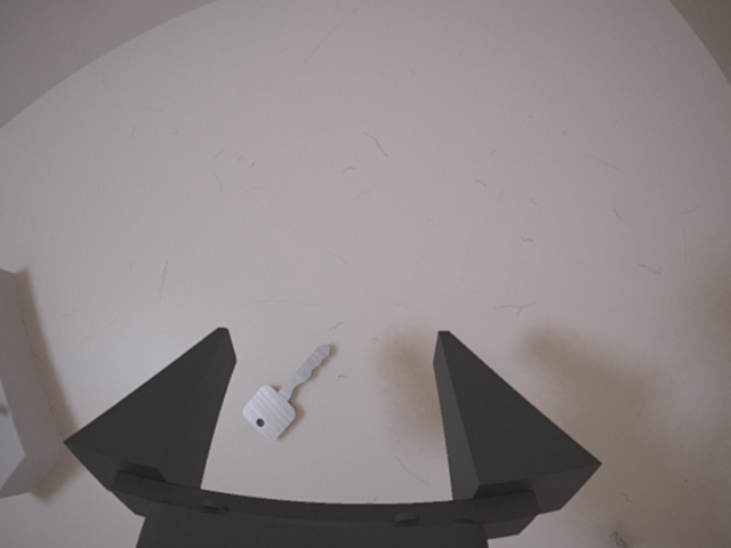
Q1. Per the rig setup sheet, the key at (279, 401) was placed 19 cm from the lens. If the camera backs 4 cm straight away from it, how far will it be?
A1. 23 cm.

